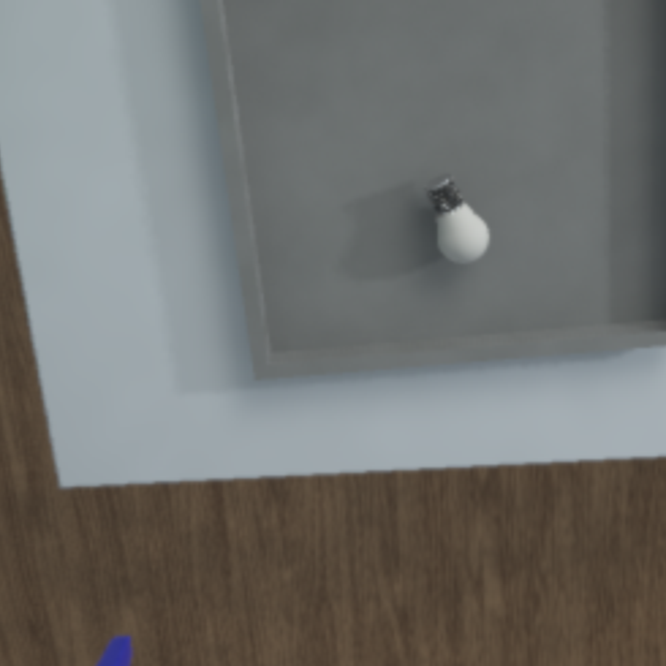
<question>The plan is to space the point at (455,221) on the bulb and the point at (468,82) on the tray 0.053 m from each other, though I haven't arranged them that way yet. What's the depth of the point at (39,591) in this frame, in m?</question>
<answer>The point at (39,591) sits 1.309 m from the camera.</answer>
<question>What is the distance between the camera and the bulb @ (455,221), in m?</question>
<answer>The bulb @ (455,221) sits 0.427 m from the camera.</answer>
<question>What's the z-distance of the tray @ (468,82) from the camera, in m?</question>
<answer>The z-distance from the camera to the tray @ (468,82) is 0.421 m.</answer>
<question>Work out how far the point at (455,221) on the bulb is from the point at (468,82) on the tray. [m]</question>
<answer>The distance from the point at (455,221) on the bulb to the point at (468,82) on the tray is 0.062 m.</answer>
